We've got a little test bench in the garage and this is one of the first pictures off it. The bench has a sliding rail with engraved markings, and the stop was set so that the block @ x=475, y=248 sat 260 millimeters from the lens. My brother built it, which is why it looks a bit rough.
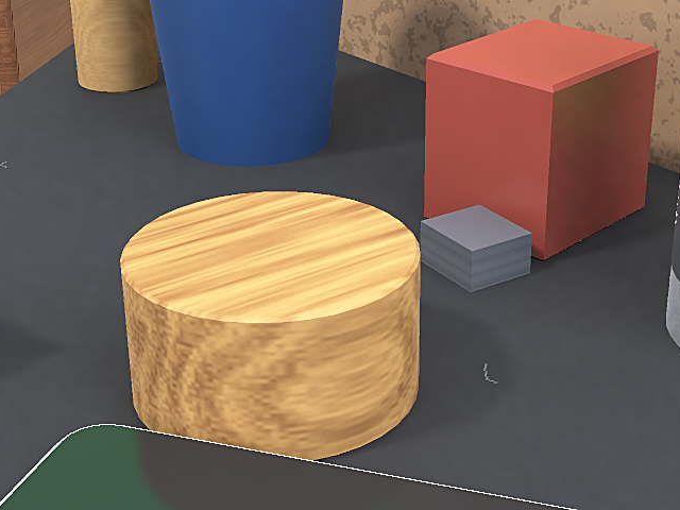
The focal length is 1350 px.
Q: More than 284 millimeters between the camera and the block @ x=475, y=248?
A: no
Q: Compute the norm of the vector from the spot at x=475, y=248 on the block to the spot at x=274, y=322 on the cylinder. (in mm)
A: I get 72 millimeters.
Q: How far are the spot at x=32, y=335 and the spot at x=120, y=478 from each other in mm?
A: I get 61 millimeters.
